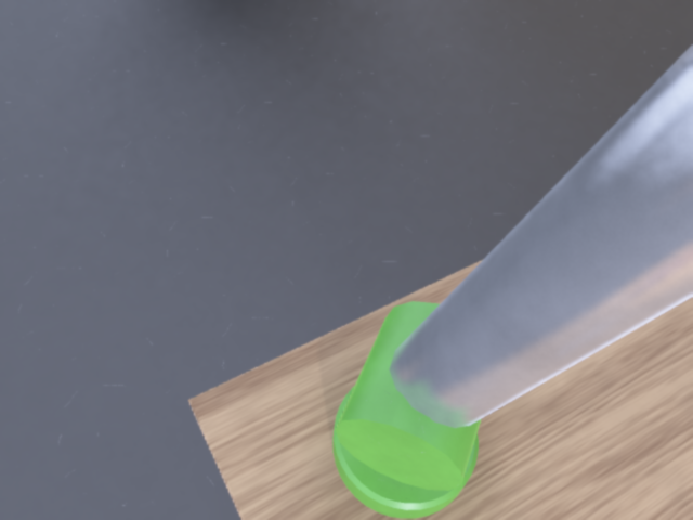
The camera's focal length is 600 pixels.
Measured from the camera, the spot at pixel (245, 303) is 63.1 inches away.
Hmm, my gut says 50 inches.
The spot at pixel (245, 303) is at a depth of 63.1 inches.
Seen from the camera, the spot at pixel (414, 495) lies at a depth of 19.3 inches.
